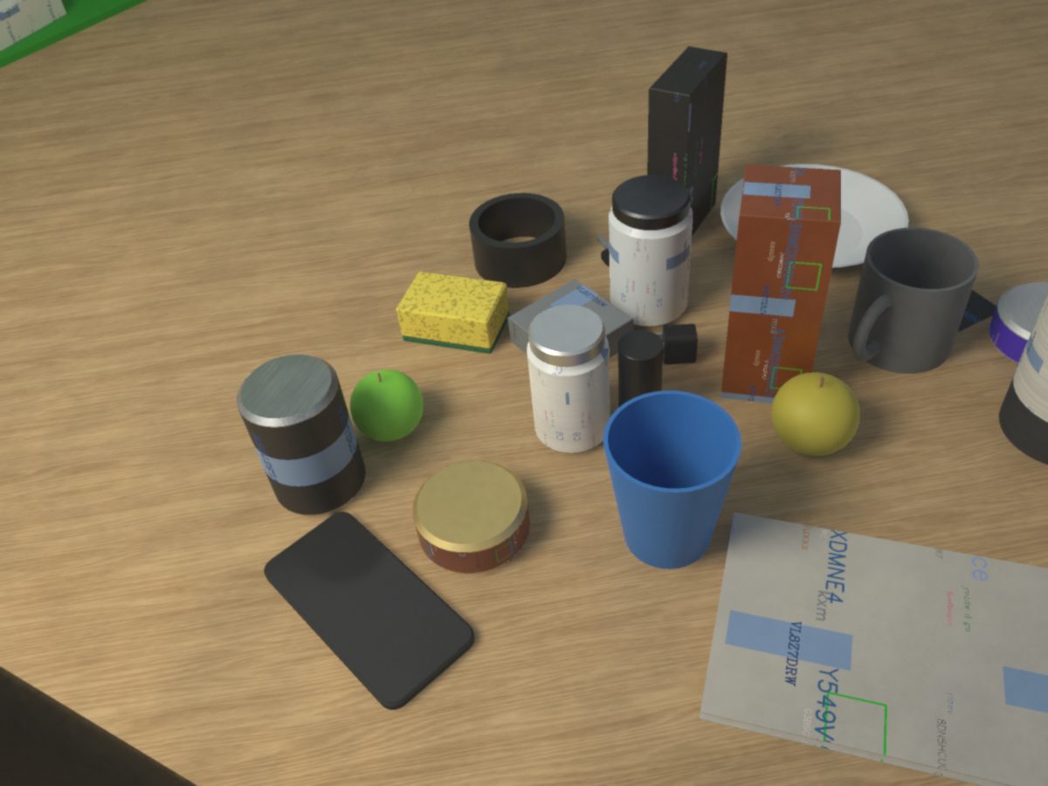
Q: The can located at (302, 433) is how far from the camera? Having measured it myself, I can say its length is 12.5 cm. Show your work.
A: True size = 12.5 cm, as given
Edge pixels: (276, 358), (327, 512)
Size in the image = √((327 − 276)² + (512 − 358)²) = 162 px
Focal length ≈ 920 px
Depth = focal length × true size / size in the image = 920 × 12.5 / 162 = 71.0 cm
